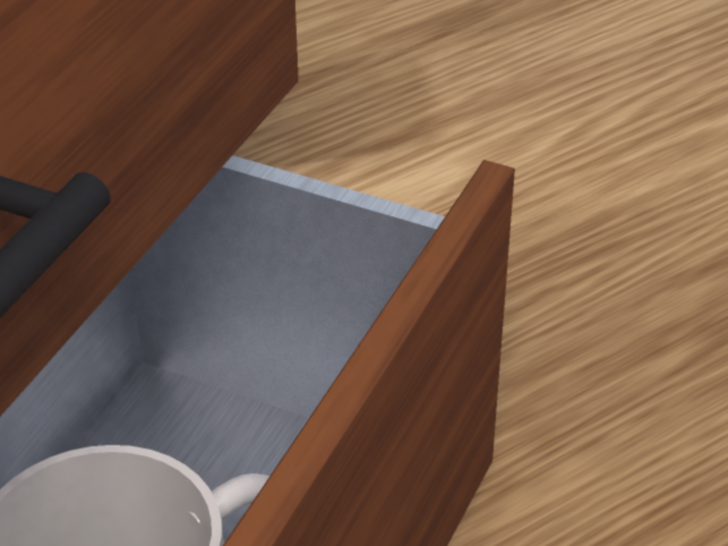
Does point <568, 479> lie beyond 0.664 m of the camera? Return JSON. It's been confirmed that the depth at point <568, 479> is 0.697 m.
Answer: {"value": true}
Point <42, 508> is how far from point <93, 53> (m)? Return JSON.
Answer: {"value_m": 0.175}
